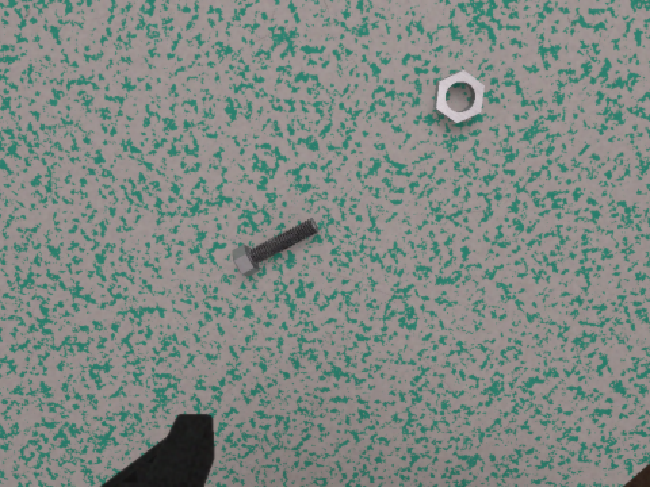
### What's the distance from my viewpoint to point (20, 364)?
31.4 cm

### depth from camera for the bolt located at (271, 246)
28.5 cm

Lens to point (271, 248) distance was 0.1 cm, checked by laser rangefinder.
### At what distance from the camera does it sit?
I think there's been a mix-up: it looks like 28.5 cm, not 0.1 cm.

